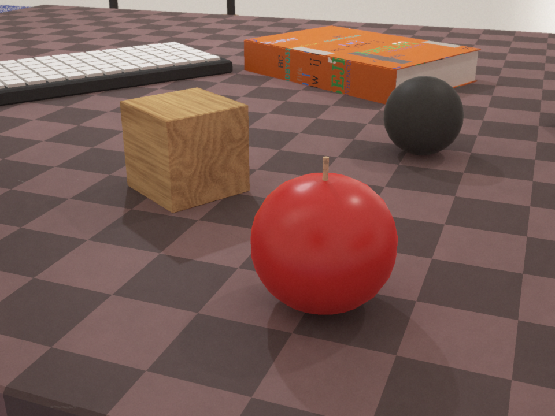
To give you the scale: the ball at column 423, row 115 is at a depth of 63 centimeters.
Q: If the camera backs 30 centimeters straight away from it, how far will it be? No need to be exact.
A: 93 centimeters.
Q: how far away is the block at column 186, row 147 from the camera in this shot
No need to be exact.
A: Approximately 54 centimeters.
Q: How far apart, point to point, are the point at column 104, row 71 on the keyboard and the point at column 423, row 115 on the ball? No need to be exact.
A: Approximately 48 centimeters.
